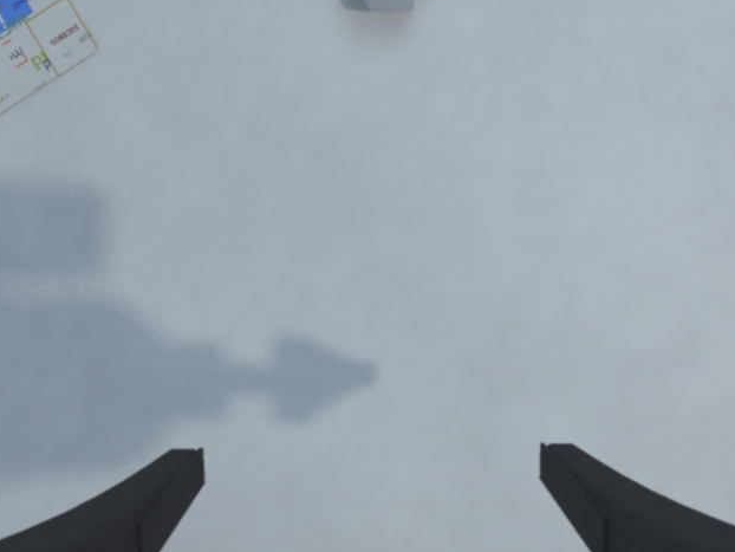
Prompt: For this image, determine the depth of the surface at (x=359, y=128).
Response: 14.9cm

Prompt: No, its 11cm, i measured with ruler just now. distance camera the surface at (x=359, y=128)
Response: 11cm

